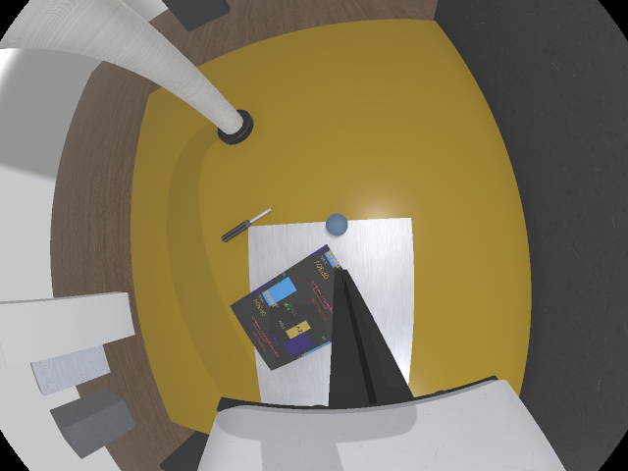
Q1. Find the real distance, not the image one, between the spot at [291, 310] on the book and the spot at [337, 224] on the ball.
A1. Around 7.2 inches

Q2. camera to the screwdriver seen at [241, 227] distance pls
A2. Around 17.4 inches

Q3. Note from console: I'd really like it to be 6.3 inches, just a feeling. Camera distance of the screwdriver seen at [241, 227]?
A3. Around 17.4 inches

